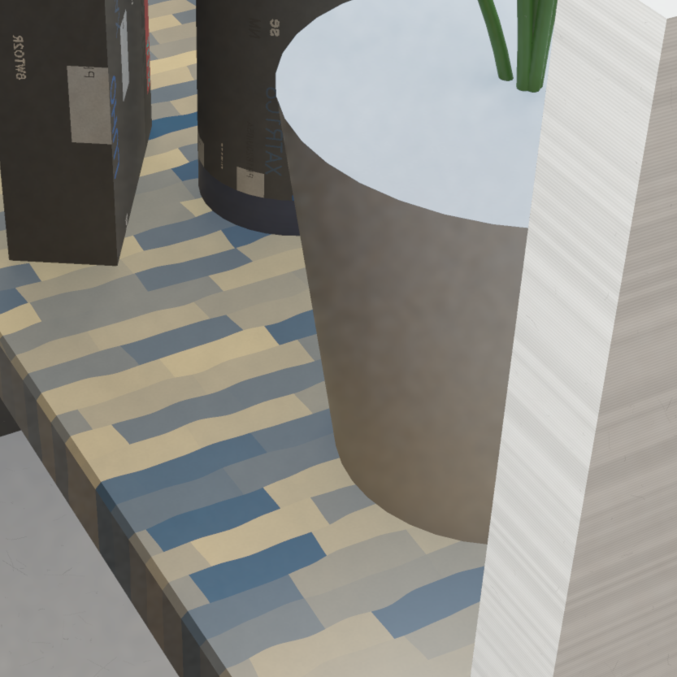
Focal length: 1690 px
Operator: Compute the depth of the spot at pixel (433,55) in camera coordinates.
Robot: Close to 45.9 centimetres.
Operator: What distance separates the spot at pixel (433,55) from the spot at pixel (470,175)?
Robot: Approximately 6.2 centimetres.
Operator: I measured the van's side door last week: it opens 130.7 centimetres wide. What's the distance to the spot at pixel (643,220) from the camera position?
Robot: The spot at pixel (643,220) sits about 21.1 centimetres away.
